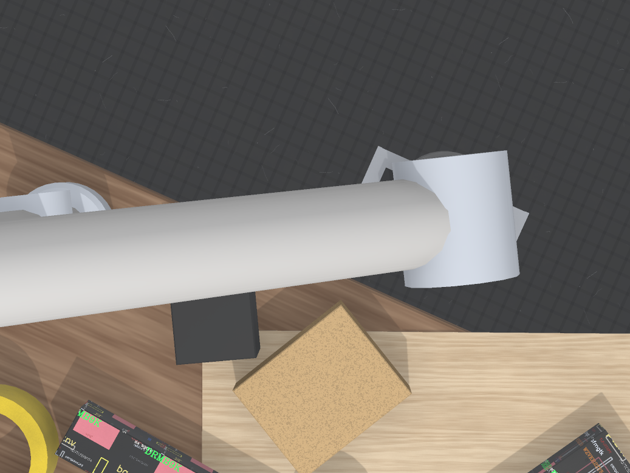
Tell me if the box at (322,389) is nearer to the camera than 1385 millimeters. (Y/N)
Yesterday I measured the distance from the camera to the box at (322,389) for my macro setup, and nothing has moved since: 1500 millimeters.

N.

